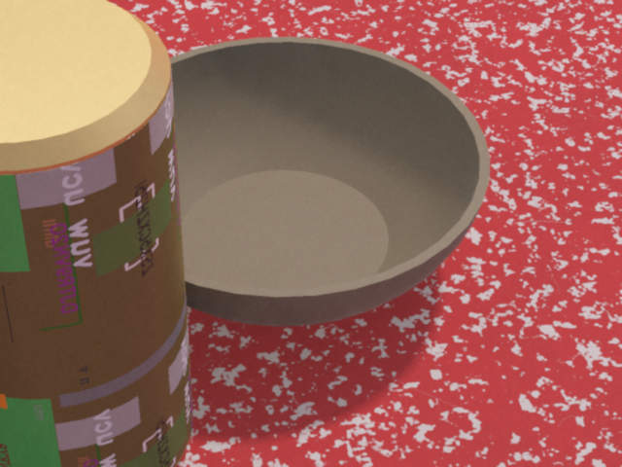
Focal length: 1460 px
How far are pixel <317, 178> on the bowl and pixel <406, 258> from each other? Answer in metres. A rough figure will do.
0.05 meters

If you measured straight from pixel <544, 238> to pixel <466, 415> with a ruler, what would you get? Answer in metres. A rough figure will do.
0.08 meters

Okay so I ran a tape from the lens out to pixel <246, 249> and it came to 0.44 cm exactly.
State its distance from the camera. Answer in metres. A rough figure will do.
Roughly 0.44 meters. The 0.44 cm figure must have the wrong number or unit.

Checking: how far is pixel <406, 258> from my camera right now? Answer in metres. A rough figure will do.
0.44 meters

